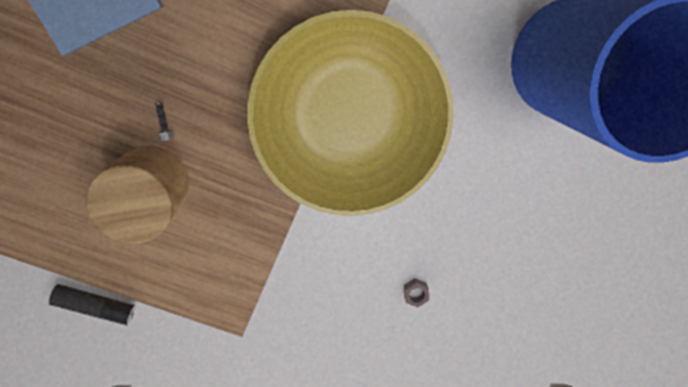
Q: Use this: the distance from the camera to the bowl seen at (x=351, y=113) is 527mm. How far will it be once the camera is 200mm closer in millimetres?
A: 327mm
